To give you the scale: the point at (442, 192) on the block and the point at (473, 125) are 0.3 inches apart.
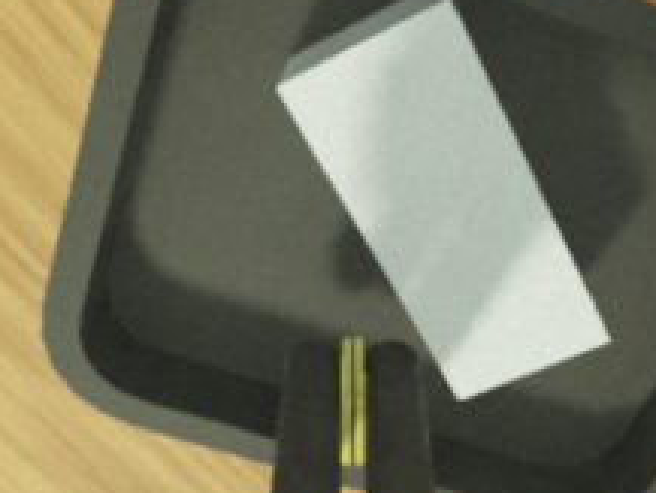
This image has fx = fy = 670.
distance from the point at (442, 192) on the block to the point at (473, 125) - 0.3 inches
